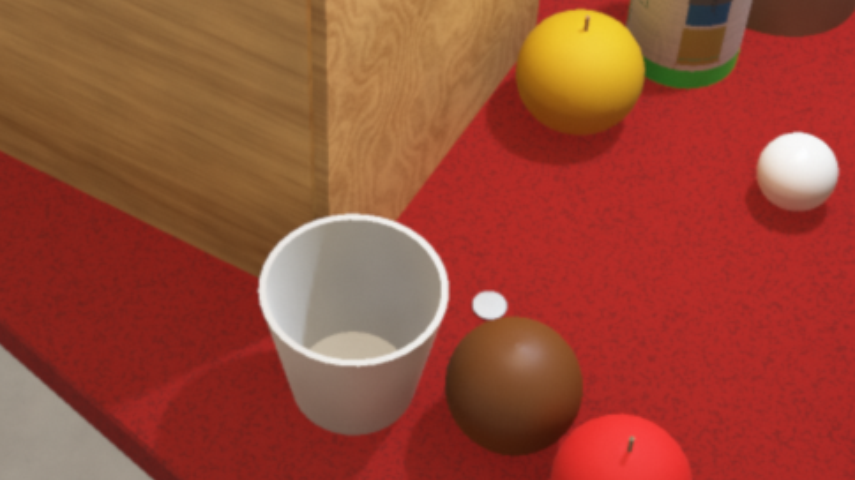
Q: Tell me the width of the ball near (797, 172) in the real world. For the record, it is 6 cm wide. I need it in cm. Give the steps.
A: True span: about 6.0 cm (your figure)
There's nothing to calculate: the width is 6.0 cm.
